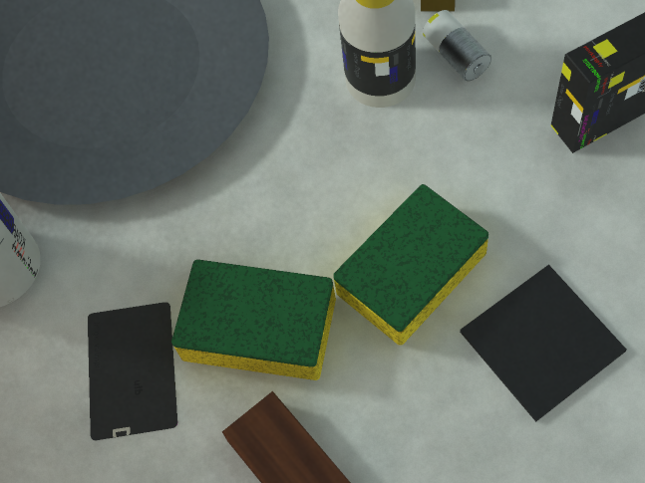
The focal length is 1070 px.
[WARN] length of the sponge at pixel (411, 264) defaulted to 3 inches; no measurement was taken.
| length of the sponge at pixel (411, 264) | 4 inches |
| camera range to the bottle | 28 inches |
